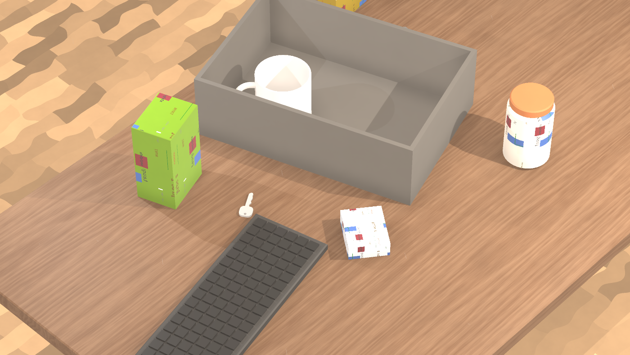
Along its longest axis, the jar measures 14 centimetres.
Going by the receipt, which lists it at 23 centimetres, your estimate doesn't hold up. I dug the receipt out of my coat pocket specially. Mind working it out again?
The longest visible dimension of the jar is 23 centimetres.
